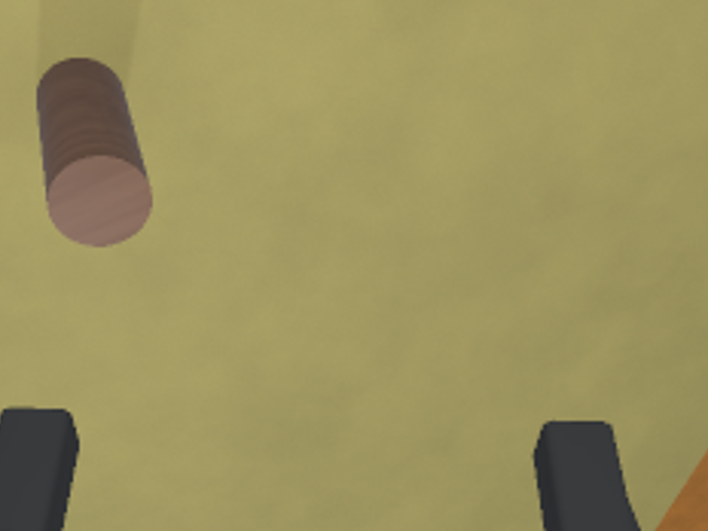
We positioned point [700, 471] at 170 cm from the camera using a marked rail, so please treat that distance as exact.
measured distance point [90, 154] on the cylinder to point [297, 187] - 10 cm.
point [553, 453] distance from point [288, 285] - 24 cm.
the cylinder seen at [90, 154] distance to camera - 22 cm.
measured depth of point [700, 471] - 170 cm.
